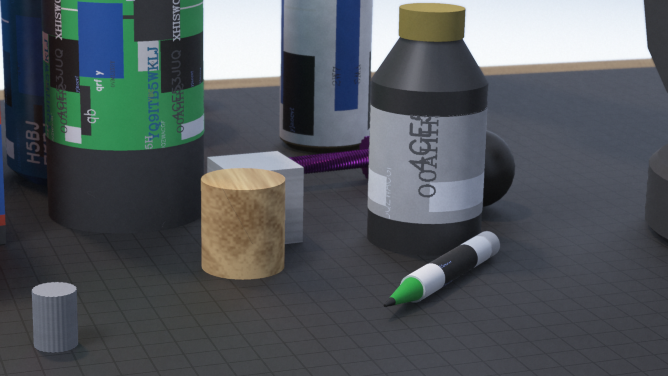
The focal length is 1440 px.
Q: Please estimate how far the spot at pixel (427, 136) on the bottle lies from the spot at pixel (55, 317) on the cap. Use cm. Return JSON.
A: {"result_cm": 19.3}
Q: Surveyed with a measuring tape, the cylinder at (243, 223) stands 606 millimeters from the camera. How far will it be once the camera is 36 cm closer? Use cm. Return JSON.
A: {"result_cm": 24.6}
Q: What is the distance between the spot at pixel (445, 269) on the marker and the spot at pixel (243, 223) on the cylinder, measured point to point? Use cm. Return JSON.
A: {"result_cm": 8.7}
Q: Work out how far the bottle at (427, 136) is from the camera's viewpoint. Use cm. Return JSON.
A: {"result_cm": 63.4}
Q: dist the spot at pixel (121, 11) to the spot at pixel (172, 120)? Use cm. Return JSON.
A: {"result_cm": 5.7}
